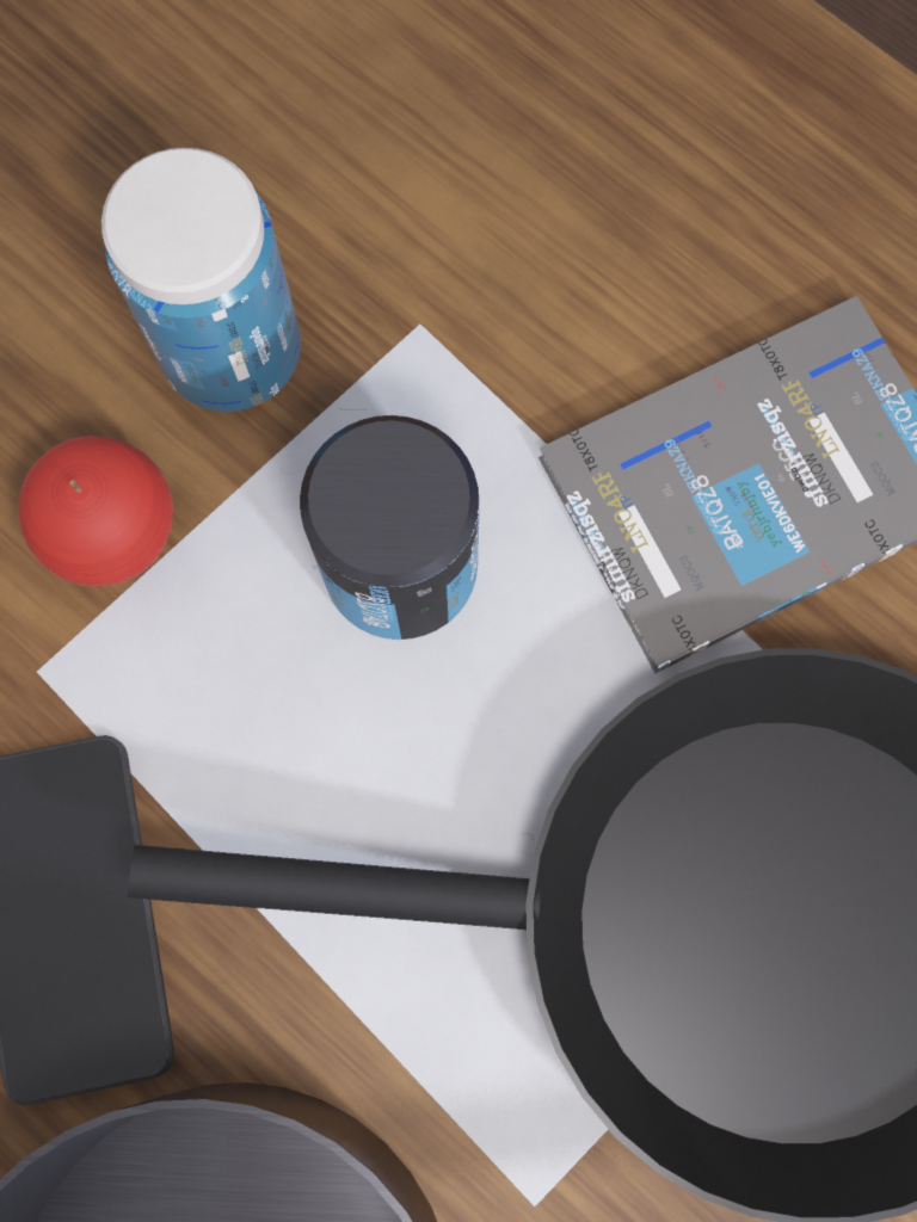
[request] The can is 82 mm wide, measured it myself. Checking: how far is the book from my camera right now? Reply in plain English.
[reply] The book is at a depth of 813 mm.
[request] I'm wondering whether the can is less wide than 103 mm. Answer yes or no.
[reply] yes
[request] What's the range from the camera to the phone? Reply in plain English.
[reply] Measured from the camera, the phone is 767 mm away.
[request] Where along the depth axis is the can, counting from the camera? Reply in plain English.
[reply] The can has a depth from the camera of 693 mm.
